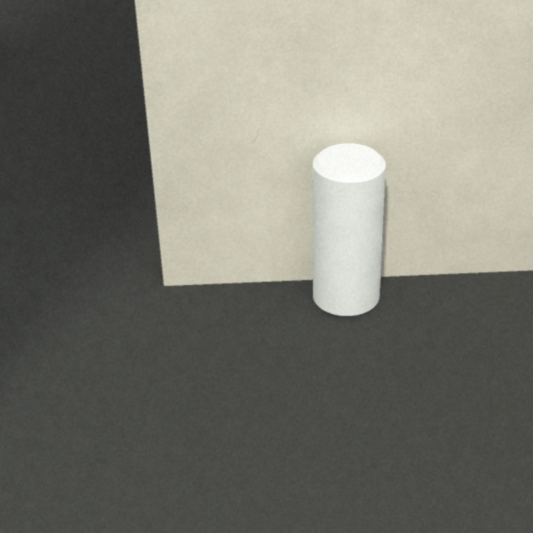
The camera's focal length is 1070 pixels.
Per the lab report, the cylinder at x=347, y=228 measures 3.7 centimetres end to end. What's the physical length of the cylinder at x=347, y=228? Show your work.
Real size = 3.7 cm (your figure)
So the length is 3.7 cm.
